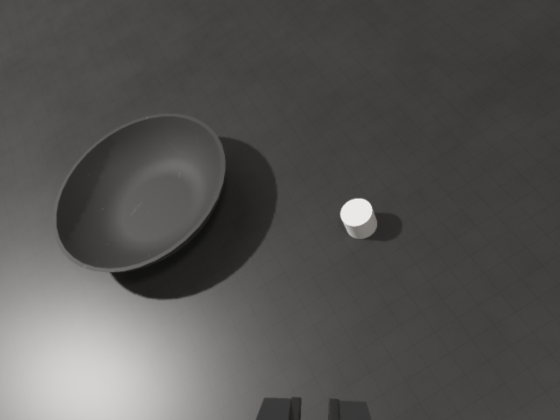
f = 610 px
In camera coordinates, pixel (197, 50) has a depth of 57.9 centimetres.
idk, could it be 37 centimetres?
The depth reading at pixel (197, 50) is 57.9 centimetres.
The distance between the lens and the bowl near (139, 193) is 49.7 centimetres.
